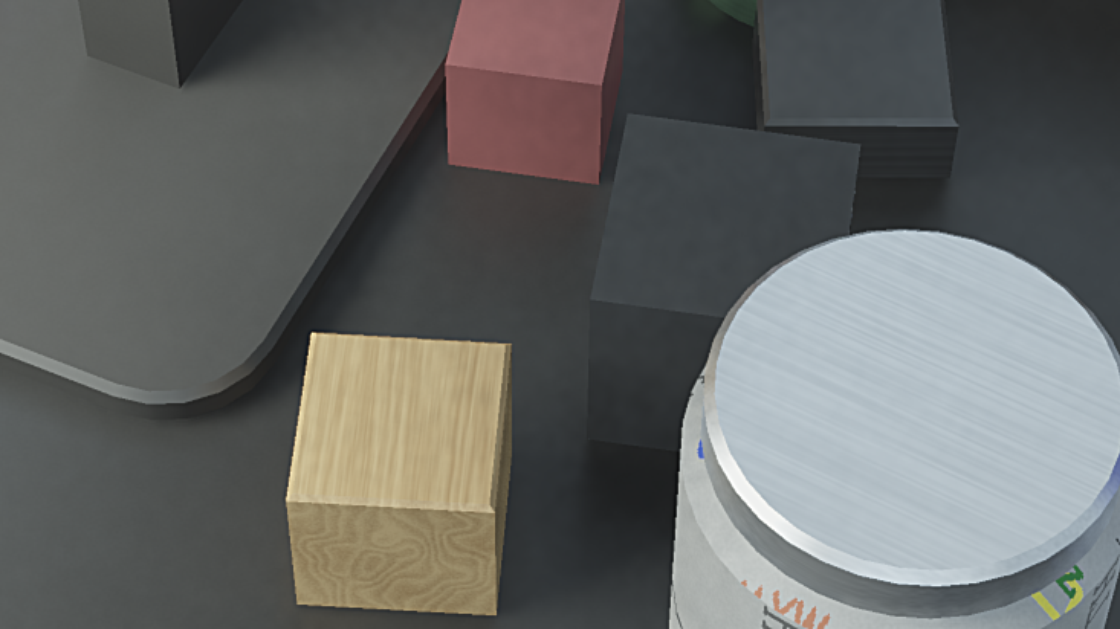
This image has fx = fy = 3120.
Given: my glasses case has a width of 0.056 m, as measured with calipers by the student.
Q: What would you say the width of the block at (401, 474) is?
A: About 0.044 m
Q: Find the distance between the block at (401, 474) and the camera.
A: About 0.634 m
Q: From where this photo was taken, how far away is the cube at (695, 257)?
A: About 0.662 m
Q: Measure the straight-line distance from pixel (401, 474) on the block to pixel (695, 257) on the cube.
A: About 0.078 m
